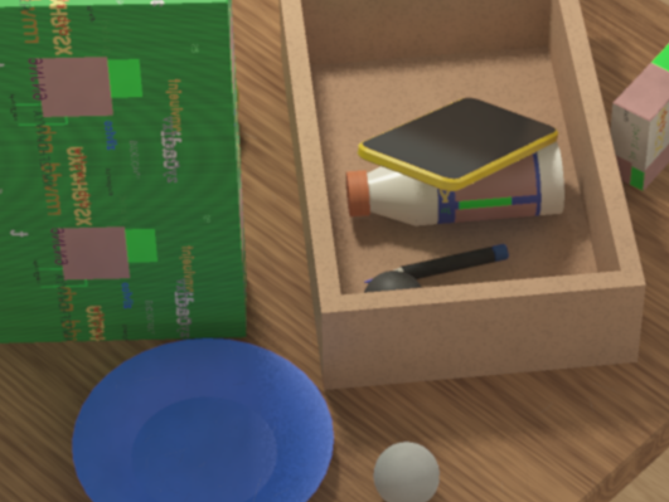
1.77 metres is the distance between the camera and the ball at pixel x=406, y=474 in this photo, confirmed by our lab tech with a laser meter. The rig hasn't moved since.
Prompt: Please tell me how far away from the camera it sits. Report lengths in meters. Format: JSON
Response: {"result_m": 1.77}

